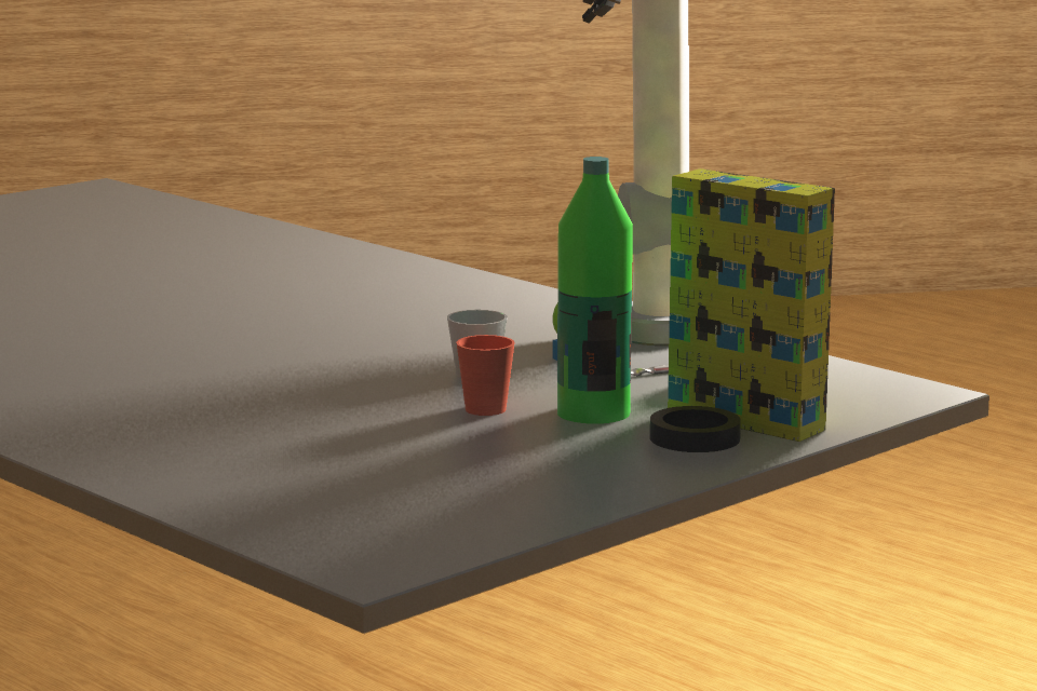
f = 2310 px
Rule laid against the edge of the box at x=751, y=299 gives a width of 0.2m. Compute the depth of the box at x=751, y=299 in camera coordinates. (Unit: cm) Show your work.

Physical size = 20.0 cm, as given
Edge pixels: (669, 302), (829, 308)
Apparent size = √((829 - 669)² + (308 - 302)²) = 160 px
Distance = focal length × physical size / apparent size = 2310 × 20.0 / 160 = 288.8 cm
